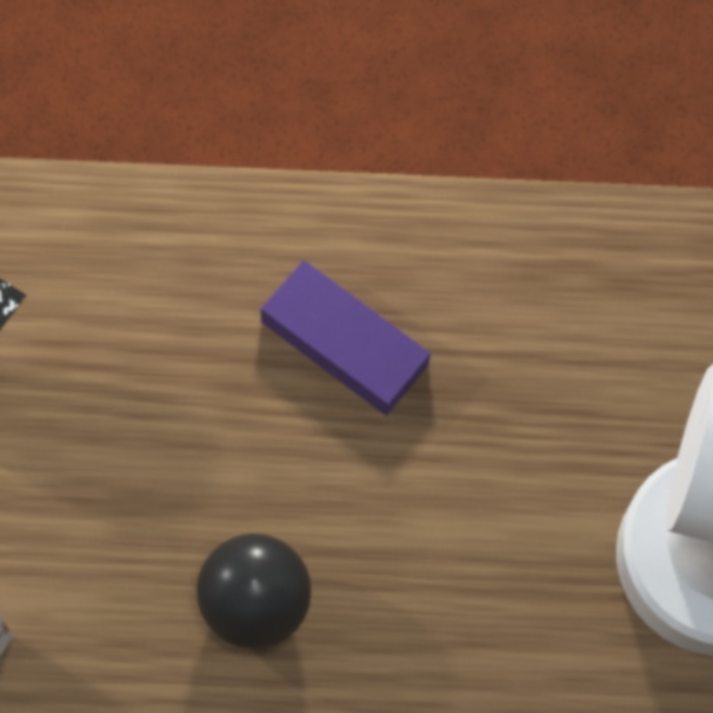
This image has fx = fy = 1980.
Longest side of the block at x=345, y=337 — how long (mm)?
102
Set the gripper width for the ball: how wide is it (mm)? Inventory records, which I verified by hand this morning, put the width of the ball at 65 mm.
65
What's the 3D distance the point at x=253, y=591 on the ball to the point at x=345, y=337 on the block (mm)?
184
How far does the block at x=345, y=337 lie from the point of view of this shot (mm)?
1207
